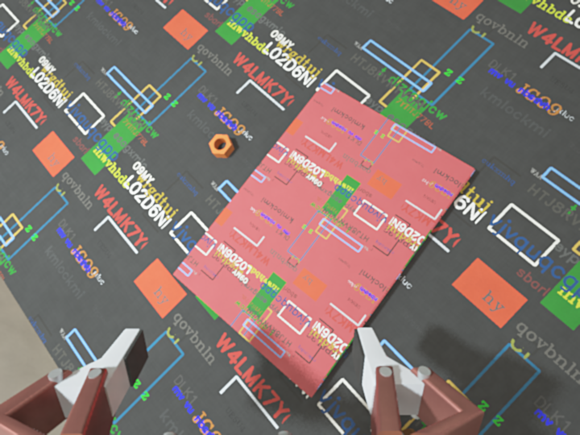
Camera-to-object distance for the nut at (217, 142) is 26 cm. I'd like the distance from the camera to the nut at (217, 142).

It's 26 cm away.

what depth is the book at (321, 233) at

22.5 cm from the camera.

